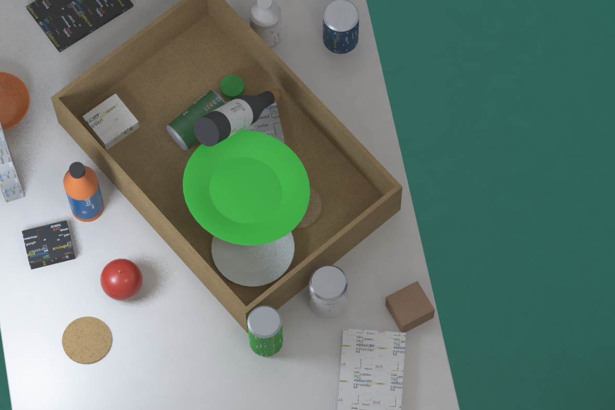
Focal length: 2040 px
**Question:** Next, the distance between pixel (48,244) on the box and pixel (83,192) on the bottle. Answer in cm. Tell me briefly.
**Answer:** Roughly 15 centimeters.

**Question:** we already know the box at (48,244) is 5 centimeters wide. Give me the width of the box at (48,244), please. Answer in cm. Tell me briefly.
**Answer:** 5 centimeters wide.

